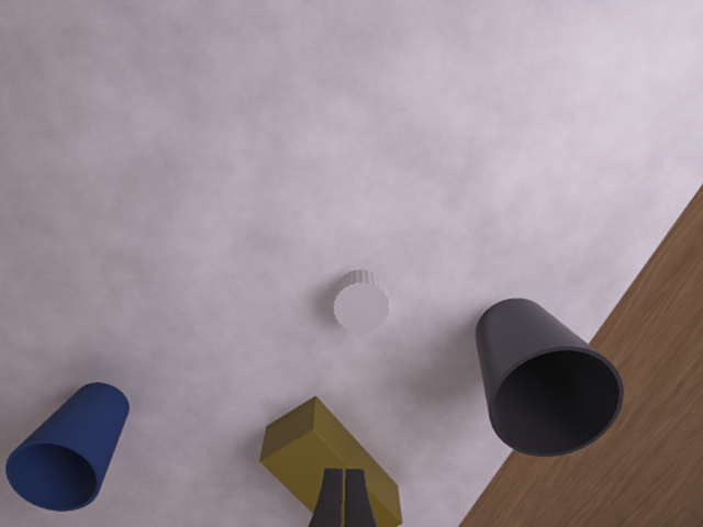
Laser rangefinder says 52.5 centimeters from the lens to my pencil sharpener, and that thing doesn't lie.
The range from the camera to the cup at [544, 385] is 42.7 centimeters.
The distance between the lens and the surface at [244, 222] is 41 centimeters.
